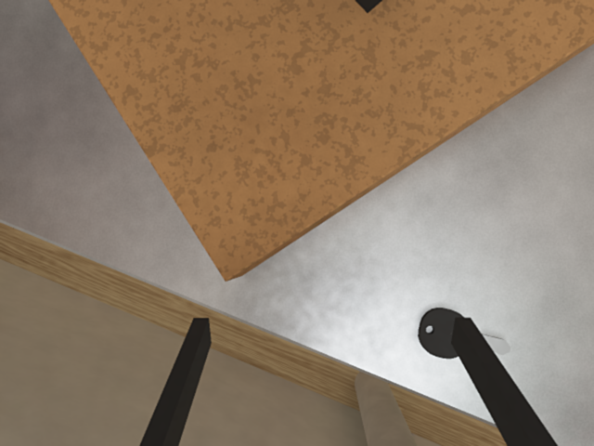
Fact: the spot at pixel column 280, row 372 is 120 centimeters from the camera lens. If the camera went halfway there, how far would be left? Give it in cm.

60 cm

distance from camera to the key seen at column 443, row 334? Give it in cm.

21.2 cm

